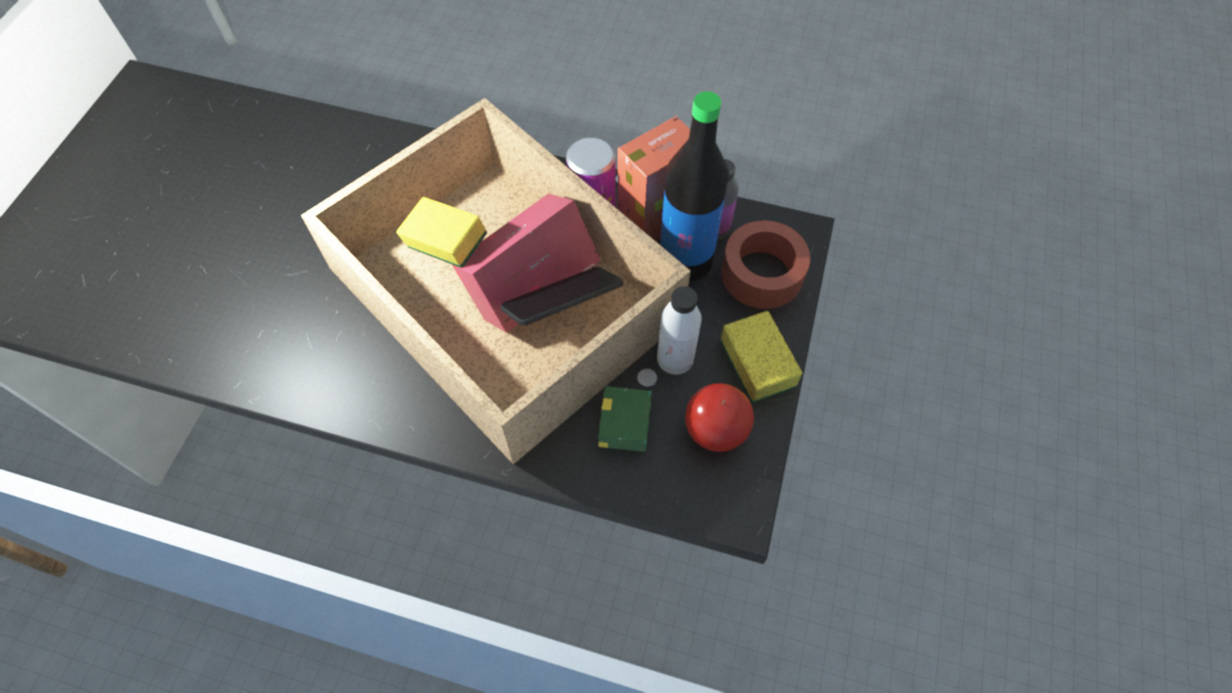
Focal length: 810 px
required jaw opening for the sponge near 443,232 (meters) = 0.068
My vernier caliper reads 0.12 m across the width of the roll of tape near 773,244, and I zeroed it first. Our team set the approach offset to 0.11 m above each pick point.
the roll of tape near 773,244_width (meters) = 0.12
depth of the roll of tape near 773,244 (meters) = 1.232
